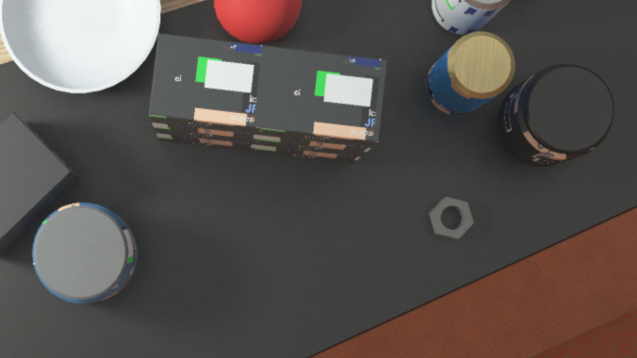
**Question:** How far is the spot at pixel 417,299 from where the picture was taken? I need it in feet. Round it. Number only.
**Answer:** 4

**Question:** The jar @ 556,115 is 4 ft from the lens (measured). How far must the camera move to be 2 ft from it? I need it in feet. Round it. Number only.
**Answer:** 2

